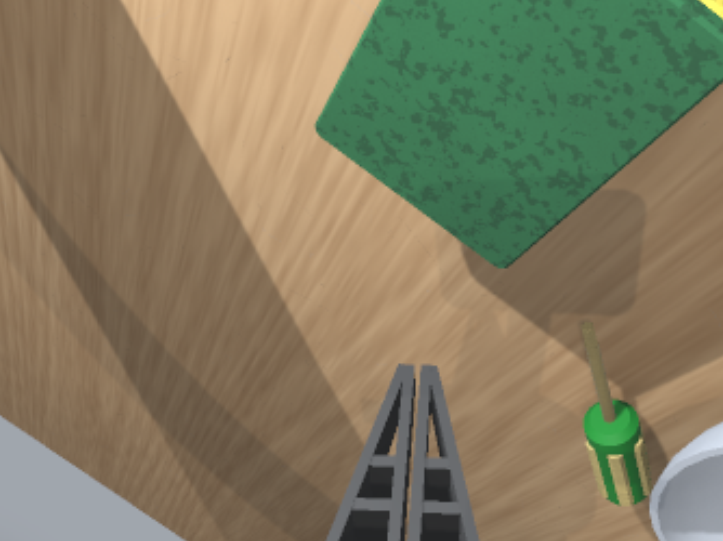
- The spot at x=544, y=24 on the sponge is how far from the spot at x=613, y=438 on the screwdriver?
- 201 millimeters
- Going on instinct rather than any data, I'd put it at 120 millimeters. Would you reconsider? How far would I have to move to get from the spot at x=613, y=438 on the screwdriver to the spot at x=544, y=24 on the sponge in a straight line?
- 201 millimeters
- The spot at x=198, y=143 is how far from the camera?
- 370 millimeters
